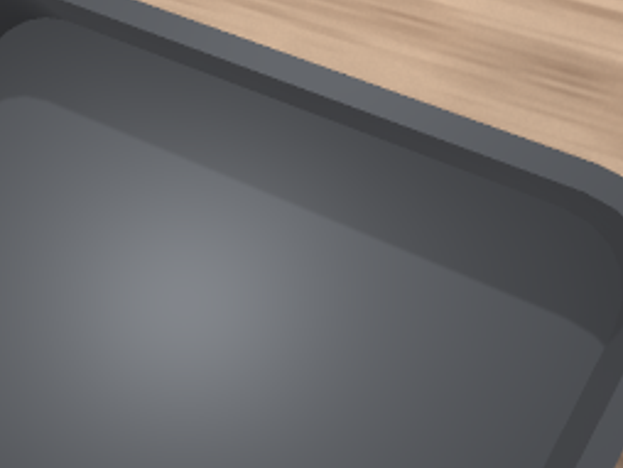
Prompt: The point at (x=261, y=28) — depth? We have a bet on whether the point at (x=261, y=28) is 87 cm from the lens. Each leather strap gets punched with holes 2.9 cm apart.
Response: Depth: 20.2 cm.

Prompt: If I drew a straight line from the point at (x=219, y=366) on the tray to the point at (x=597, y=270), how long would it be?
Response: 9.5 cm

